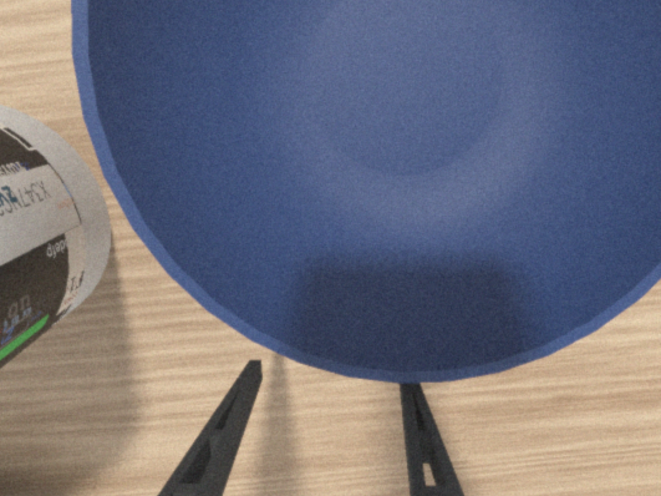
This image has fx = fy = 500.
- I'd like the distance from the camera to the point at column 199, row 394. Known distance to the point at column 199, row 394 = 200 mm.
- 200 mm.
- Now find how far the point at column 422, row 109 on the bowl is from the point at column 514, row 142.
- 32 mm.
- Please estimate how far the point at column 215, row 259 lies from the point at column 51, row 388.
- 111 mm.
